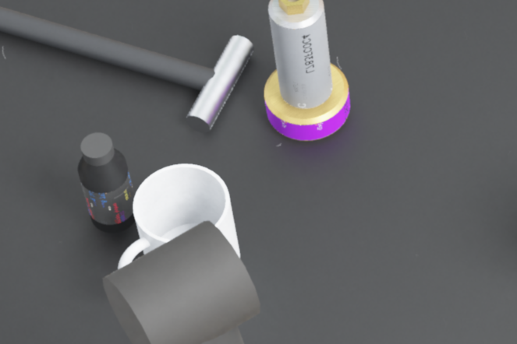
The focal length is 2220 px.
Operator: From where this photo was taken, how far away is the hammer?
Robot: Around 228 centimeters.
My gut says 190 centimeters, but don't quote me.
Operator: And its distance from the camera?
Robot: Around 228 centimeters.
